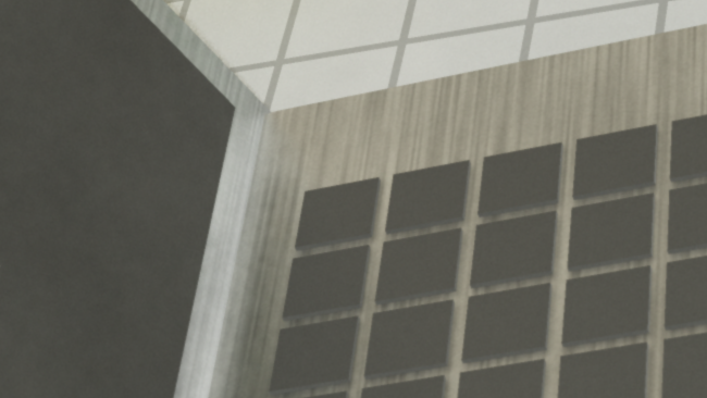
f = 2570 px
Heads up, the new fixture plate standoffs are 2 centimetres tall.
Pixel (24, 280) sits 45.1 centimetres from the camera.
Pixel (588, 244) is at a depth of 47.6 centimetres.
